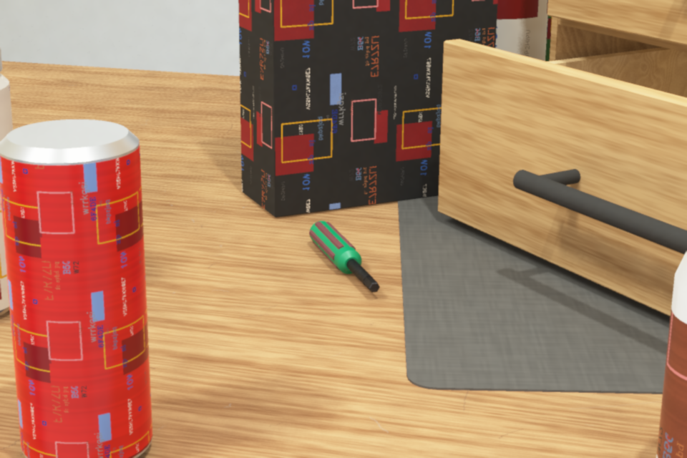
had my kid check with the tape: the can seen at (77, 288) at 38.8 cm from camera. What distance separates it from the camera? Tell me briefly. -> The can seen at (77, 288) sits 38.8 cm from the camera.
